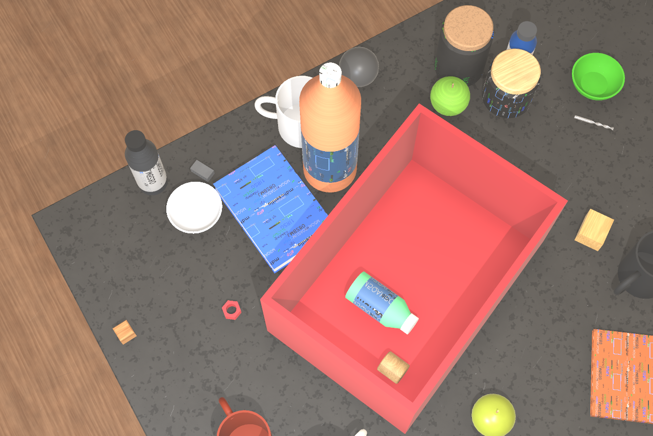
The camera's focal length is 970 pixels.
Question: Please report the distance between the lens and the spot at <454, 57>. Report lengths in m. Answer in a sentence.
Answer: Its depth is about 1.55 m.

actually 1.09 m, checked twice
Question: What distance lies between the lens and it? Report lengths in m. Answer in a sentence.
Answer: I'll go with the given 1.09 m.

